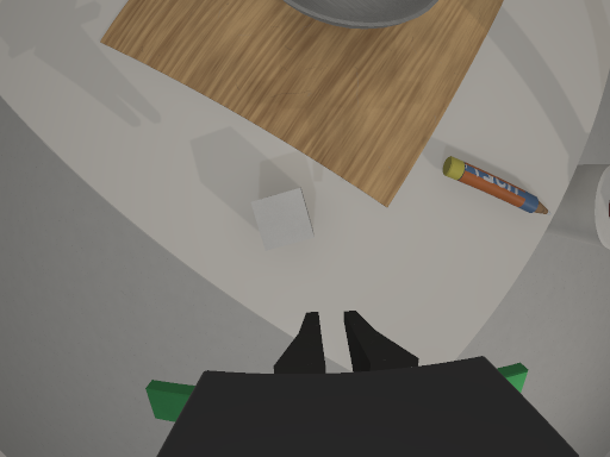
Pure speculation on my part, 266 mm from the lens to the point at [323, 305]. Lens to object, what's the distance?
232 mm.
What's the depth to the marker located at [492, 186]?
203 mm.
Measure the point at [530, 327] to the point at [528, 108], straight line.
1543 mm.
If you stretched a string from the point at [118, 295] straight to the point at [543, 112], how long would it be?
1528 mm.
